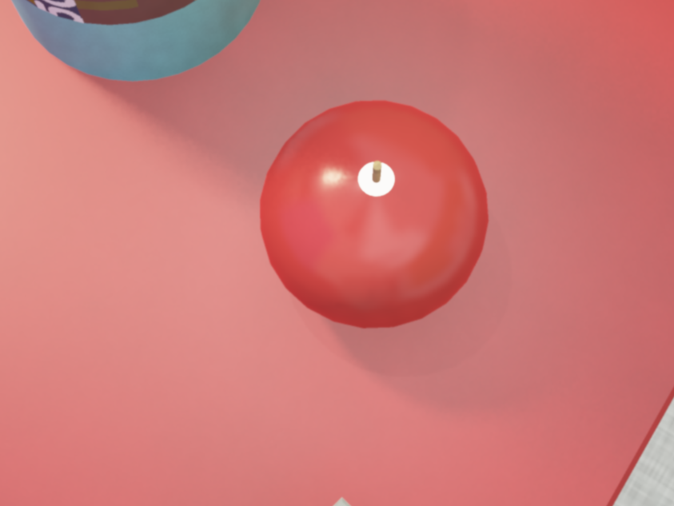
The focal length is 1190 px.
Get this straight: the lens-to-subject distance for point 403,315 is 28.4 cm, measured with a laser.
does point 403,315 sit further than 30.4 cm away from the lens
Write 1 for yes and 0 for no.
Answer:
0
